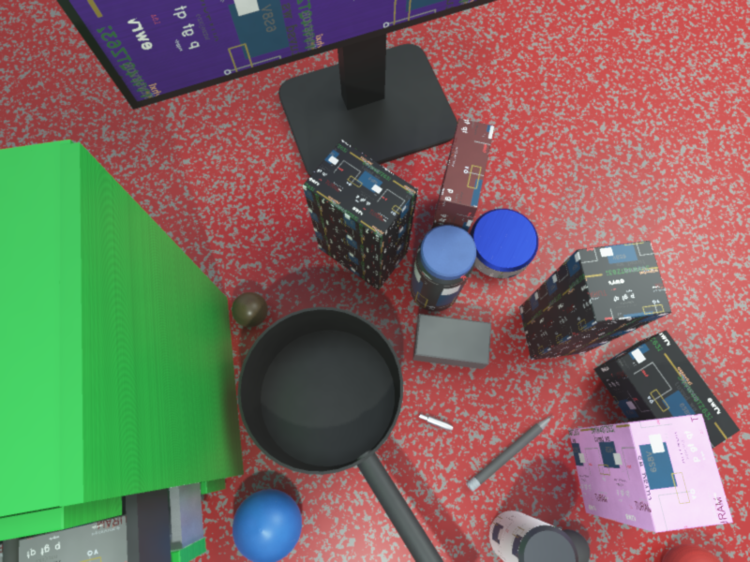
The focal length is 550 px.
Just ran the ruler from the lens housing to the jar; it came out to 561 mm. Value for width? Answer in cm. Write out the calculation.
Distance from the camera: about 56.1 cm, as given
Edges: (417, 254), (465, 280)
Apparent size = sqrt((465 - 417)^2 + (280 - 254)^2) = 55 px
True size = distance from the camera * apparent size / focal length = 56.1 * 55 / 550 = 5.6 cm
